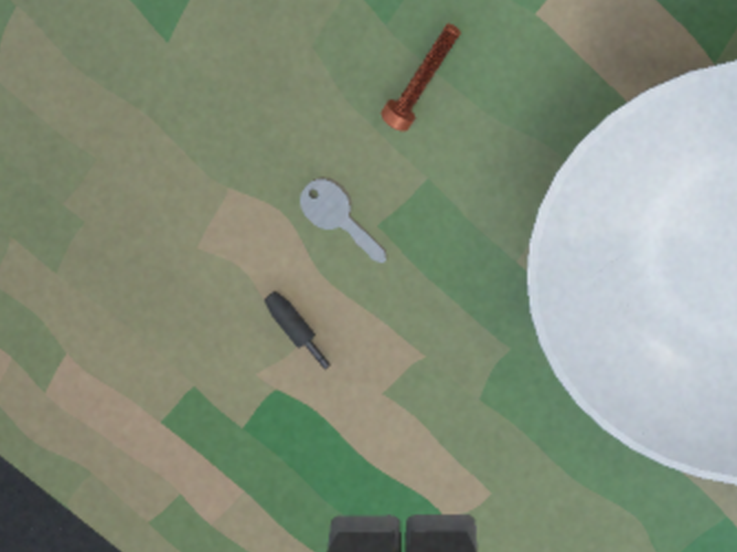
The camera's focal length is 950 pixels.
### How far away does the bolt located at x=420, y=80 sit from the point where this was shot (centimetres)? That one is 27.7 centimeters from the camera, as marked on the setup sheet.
Based on your figure, 27.7 centimeters.

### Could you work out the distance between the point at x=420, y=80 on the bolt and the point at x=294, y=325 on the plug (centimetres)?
I get 9.9 centimeters.

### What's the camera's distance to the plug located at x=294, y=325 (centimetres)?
The depth is 33 centimeters.

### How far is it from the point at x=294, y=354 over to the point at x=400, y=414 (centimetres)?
It comes to 4.4 centimeters.

